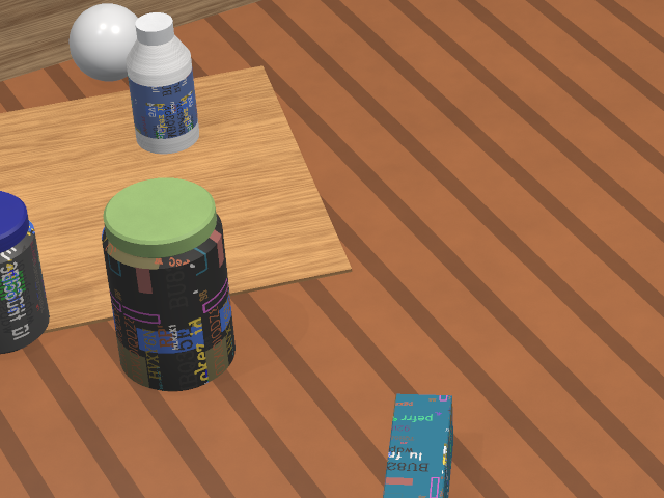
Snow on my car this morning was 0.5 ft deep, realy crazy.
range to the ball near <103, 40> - 5.8 ft
